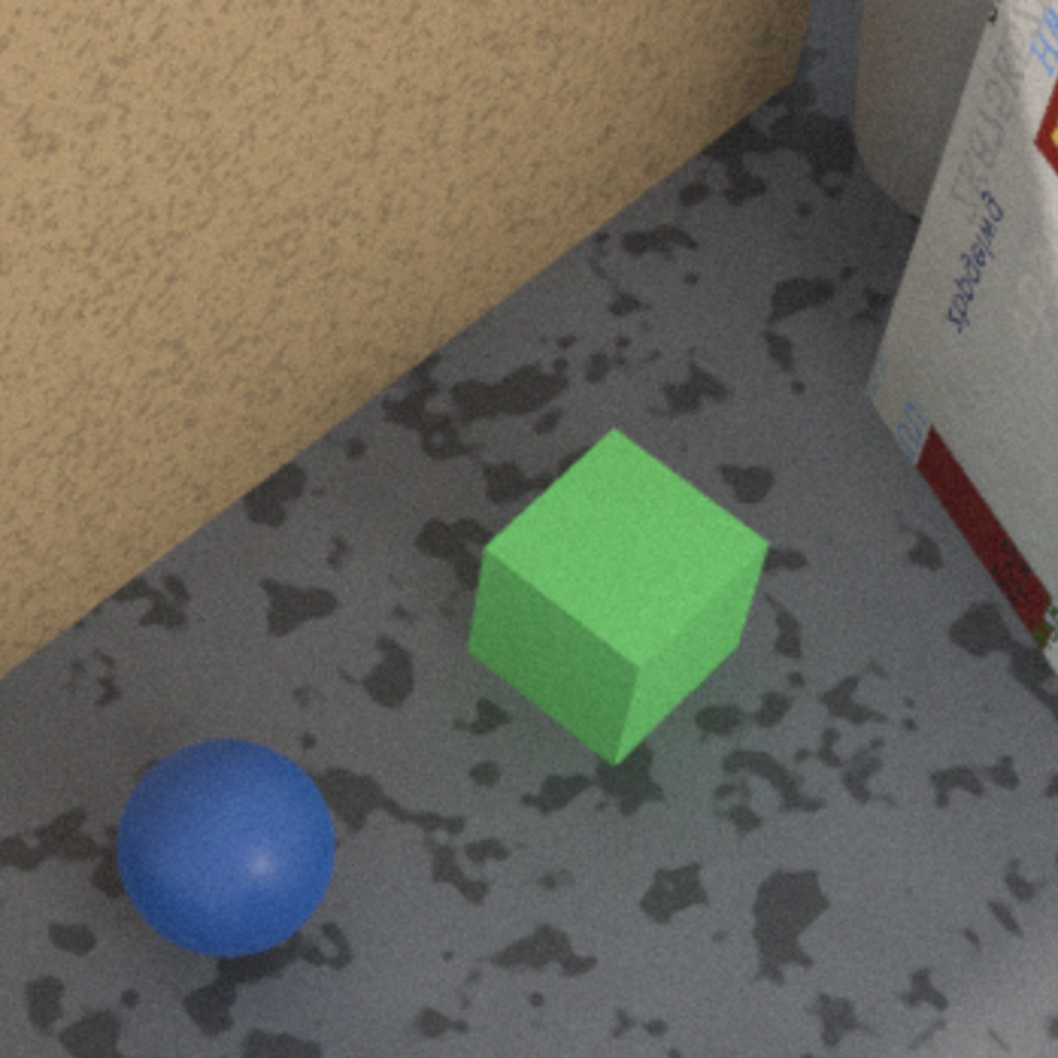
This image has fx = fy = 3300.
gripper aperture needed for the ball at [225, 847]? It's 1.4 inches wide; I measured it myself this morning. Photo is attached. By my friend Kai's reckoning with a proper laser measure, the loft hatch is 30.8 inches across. 1.4 inches.
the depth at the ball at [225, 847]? 21.4 inches.
